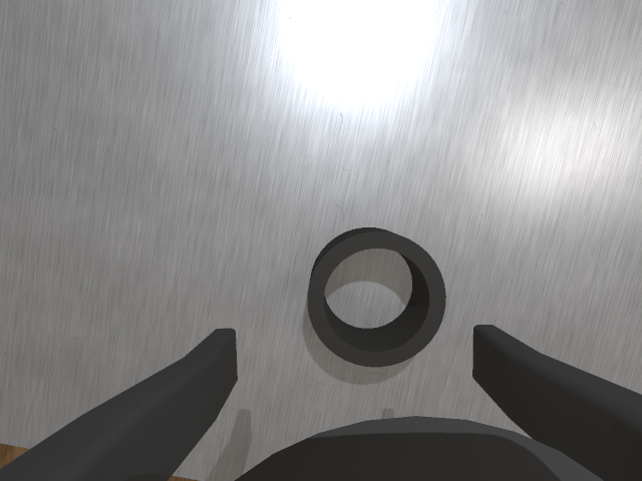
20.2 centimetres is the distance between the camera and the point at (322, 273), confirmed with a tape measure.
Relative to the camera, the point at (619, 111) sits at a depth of 23 centimetres.
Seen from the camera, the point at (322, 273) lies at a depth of 20.2 centimetres.
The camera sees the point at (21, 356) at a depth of 24.9 centimetres.
